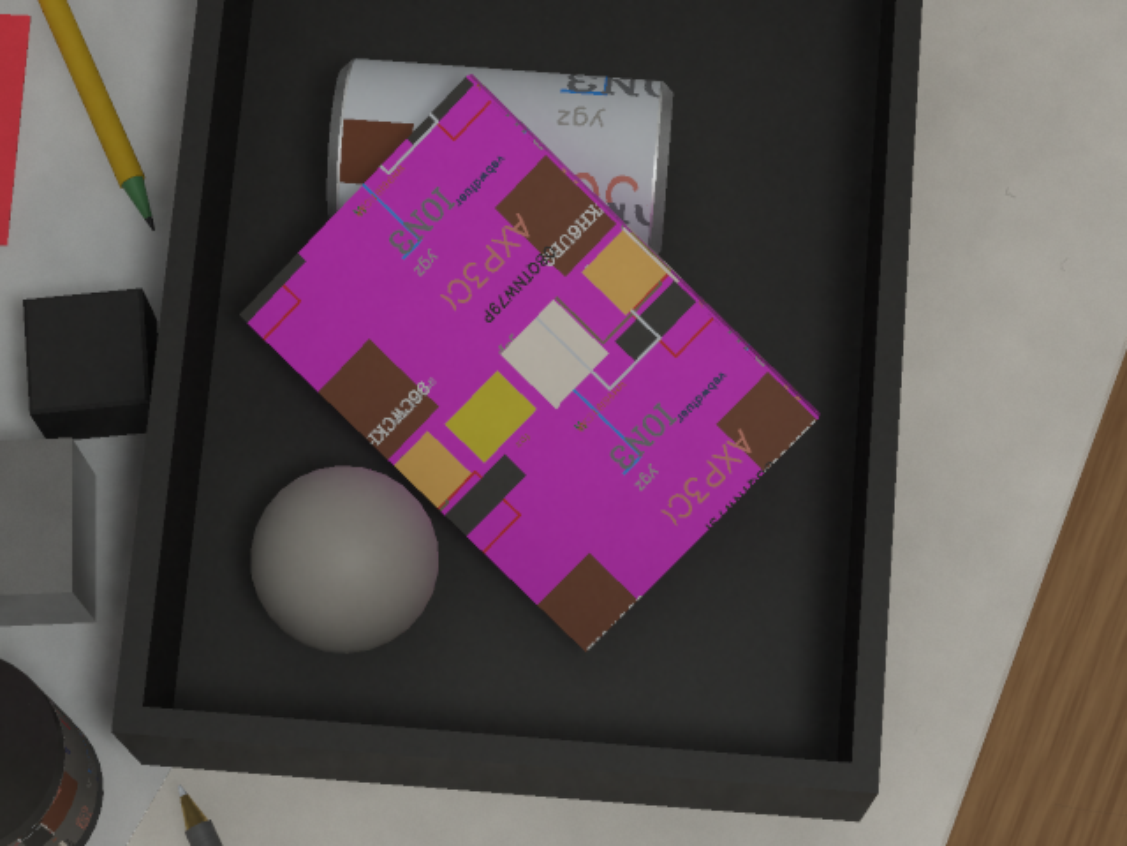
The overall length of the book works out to 17.2 centimeters.
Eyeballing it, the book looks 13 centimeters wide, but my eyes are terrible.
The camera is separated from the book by 111.4 centimeters.
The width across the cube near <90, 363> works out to 4.5 centimeters.
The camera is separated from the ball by 108.2 centimeters.
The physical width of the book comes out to 11.9 centimeters.
